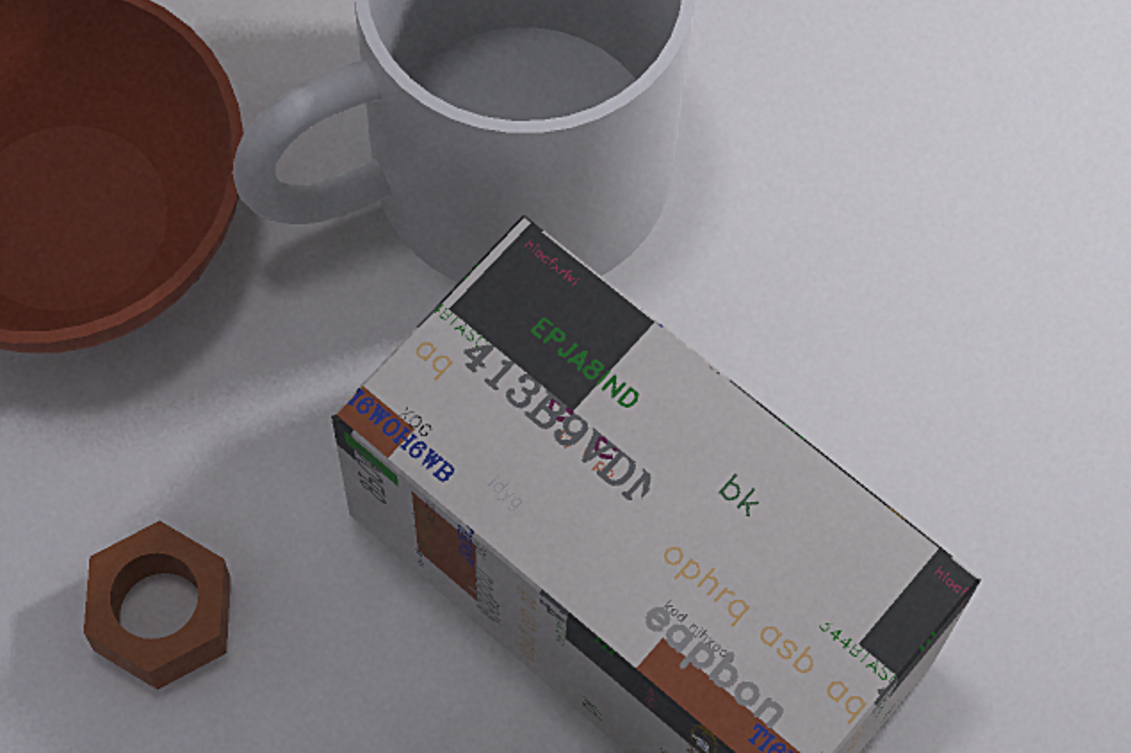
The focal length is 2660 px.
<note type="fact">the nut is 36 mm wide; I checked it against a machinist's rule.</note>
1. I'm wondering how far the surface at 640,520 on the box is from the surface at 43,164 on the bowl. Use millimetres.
202 mm
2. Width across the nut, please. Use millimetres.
36 mm
